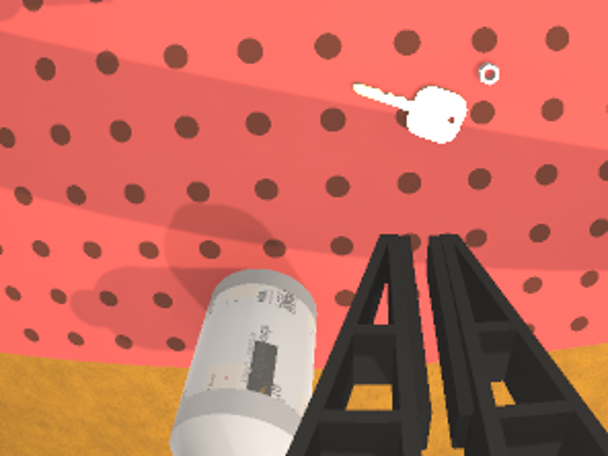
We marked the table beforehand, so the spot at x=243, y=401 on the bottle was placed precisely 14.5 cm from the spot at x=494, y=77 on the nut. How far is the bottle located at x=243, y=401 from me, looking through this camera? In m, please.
0.189 meters

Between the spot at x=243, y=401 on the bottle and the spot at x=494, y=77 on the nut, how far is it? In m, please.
0.145 meters

